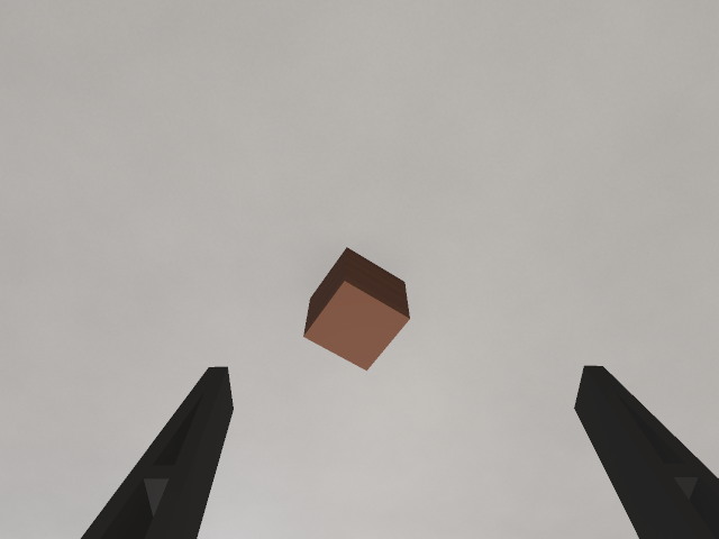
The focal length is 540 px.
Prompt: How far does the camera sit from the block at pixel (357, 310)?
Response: It's 15.9 centimeters away.

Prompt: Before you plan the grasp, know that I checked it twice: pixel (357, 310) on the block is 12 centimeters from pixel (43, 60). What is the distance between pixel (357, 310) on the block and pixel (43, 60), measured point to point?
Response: Based on your figure, 12 centimeters.

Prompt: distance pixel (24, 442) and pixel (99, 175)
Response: 13.1 centimeters

